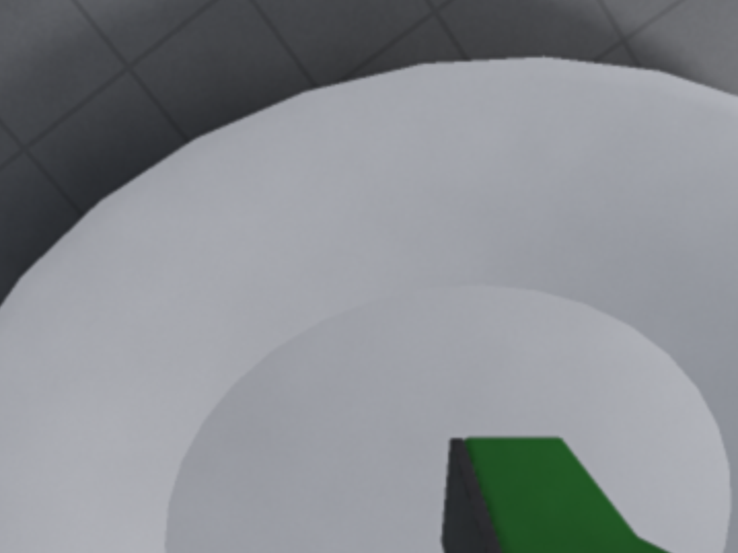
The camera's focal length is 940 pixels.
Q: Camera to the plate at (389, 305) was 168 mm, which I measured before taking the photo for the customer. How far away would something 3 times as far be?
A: 504 mm
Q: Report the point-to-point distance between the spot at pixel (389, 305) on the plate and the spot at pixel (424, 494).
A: 41 mm
